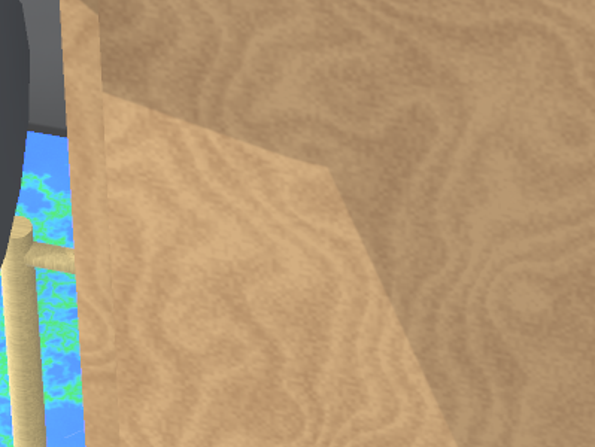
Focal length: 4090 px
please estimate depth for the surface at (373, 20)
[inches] 45 inches
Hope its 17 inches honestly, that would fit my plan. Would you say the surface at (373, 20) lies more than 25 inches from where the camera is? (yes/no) yes
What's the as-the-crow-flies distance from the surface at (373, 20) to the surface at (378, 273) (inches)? 4 inches
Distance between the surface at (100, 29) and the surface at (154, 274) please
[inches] 4 inches
